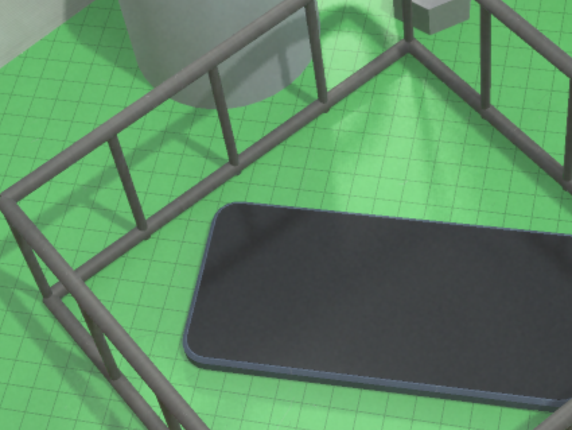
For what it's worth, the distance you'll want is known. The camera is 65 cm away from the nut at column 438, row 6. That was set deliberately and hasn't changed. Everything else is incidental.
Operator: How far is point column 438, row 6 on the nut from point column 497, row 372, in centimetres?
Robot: I get 17 cm.
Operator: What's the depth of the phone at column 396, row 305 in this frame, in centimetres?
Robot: Depth: 58 cm.
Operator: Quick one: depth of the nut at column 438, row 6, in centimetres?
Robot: Based on your figure, 65 cm.
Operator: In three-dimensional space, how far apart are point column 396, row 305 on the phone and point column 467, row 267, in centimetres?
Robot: It comes to 3 cm.
